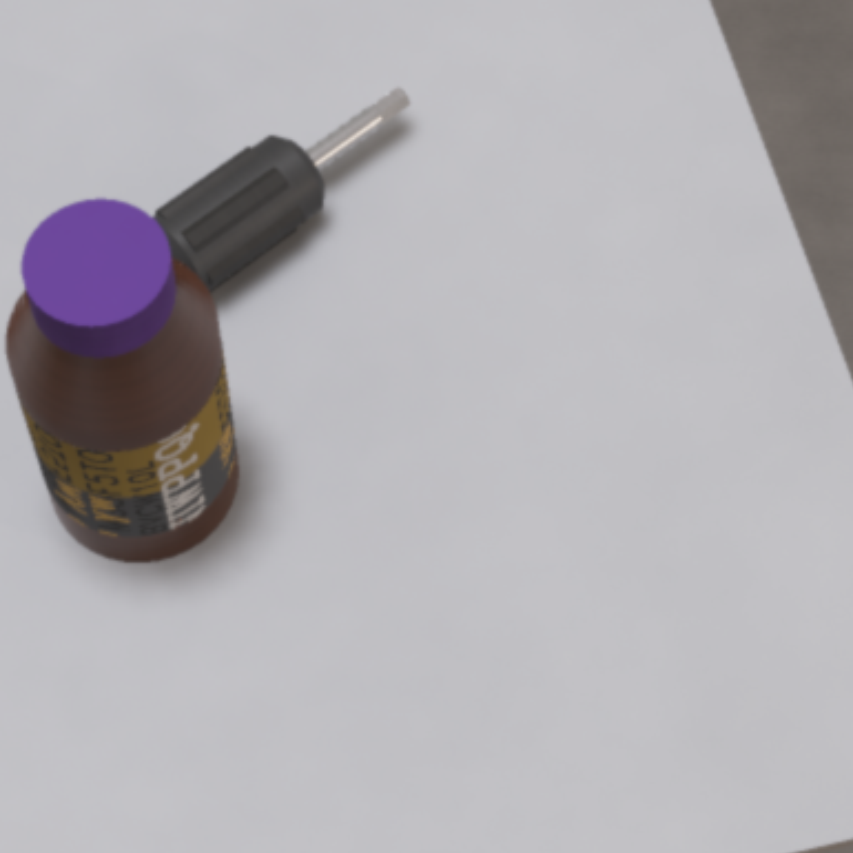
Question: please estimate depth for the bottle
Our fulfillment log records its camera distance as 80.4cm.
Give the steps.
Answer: Depth = 80.4 cm (as stated)
Answer: 80.4 cm
